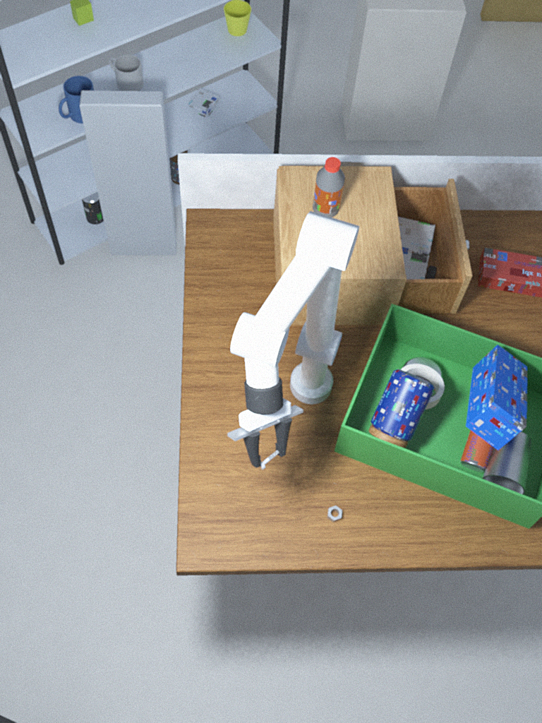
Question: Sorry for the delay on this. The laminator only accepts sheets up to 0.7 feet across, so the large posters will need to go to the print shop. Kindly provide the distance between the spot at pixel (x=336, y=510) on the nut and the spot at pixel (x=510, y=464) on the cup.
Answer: The distance is about 1.1 feet.

